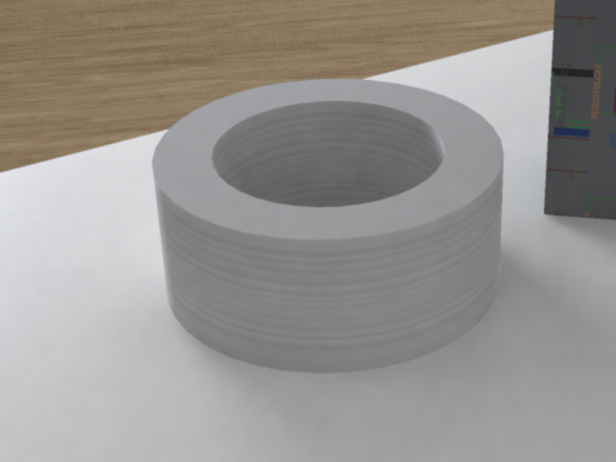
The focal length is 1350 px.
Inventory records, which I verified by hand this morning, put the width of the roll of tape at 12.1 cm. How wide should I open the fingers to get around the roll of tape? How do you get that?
True size ≈ 12.1 cm, as given
No estimate is needed, so the answer is 12.1 cm.
